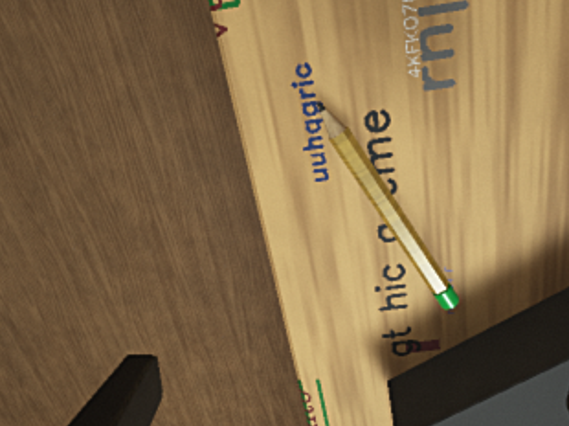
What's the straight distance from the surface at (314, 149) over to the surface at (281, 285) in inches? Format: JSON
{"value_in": 2.6}
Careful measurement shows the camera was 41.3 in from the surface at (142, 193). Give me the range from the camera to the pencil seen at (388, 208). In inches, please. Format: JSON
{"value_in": 7.5}
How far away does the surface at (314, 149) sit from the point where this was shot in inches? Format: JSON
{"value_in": 7.6}
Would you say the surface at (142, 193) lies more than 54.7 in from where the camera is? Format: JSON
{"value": false}
